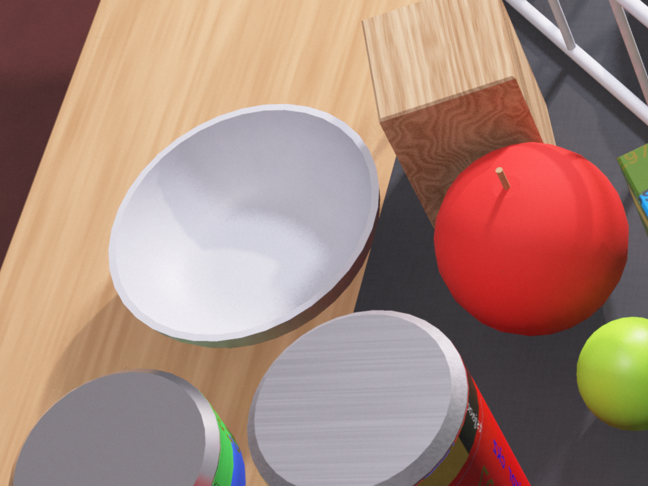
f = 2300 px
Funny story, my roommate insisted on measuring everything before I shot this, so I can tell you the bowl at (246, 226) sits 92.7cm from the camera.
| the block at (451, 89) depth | 82.9cm |
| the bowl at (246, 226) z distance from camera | 92.7cm |
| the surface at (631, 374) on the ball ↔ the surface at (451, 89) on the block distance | 12.4cm |
